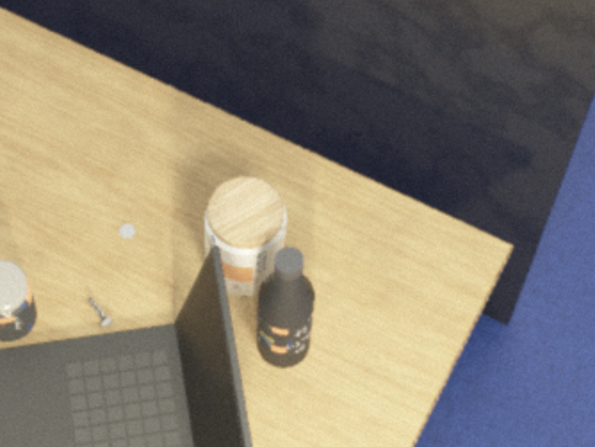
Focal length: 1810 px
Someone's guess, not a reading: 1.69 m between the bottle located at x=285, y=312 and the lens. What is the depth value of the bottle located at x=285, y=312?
~1.87 m

